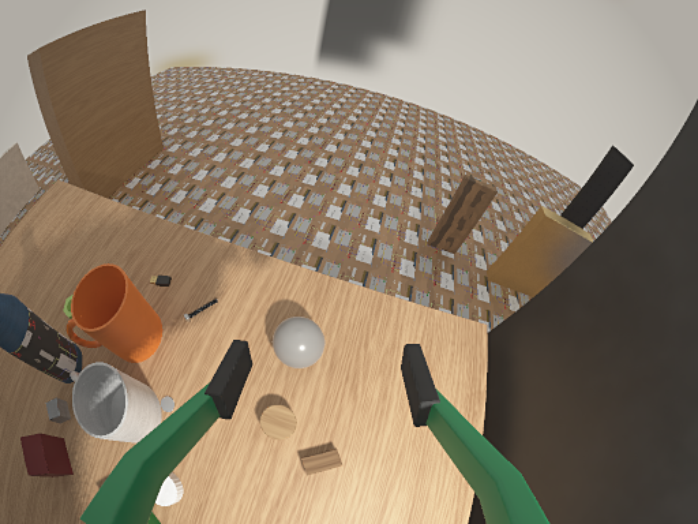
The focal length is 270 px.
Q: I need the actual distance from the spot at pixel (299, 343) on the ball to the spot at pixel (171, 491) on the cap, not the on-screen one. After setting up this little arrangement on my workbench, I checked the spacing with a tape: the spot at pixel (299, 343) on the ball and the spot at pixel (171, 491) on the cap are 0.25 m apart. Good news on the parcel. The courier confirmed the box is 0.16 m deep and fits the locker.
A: 0.25 m
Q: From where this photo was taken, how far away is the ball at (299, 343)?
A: 0.295 m
